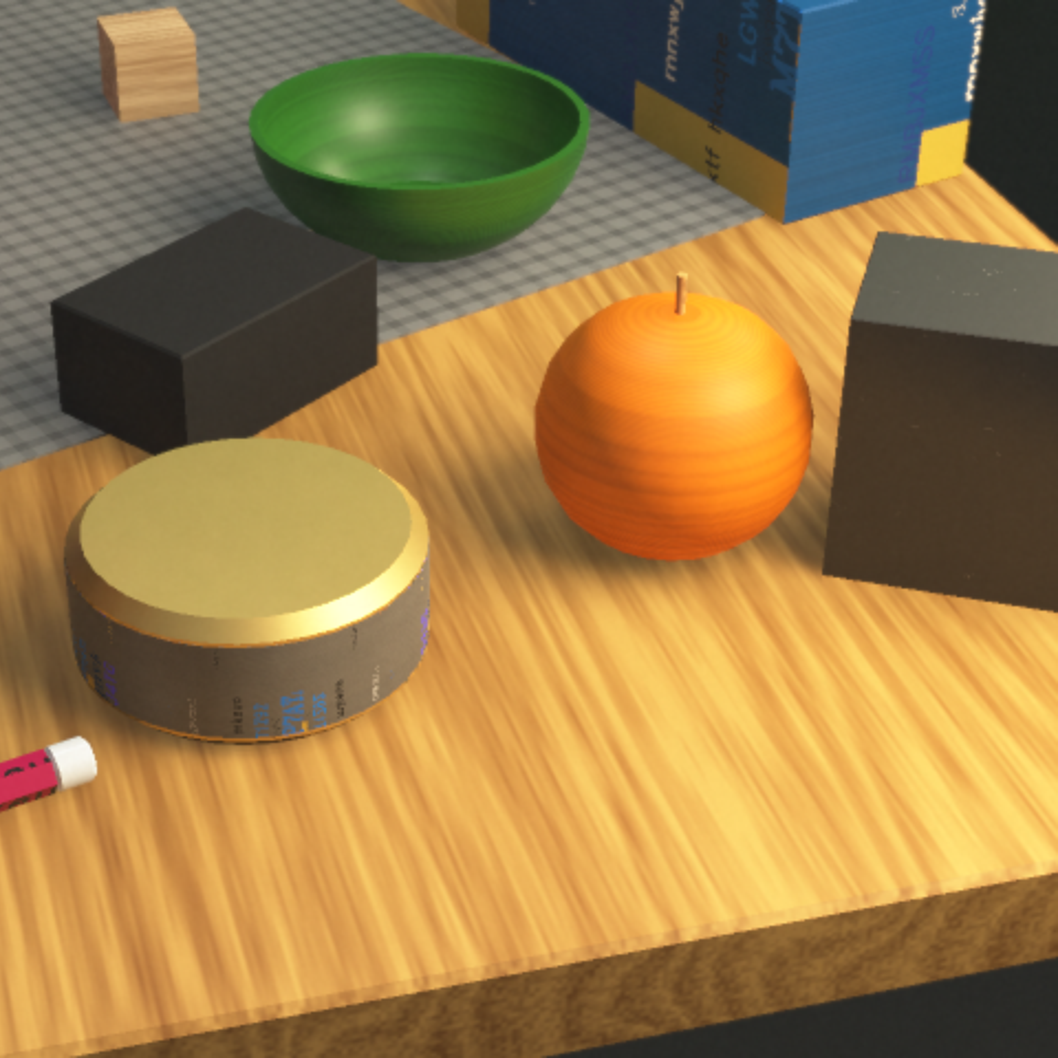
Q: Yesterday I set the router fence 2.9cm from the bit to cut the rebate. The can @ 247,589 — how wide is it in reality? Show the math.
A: Distance from the camera ≈ 53.6 cm
Edge pixels: (67, 591), (428, 591)
Apparent size = 428 - 67 = 361 px
Focal length ≈ 2350 px
True size = distance from the camera · apparent size / focal length = 53.6 · 361 / 2350 = 8.2 cm
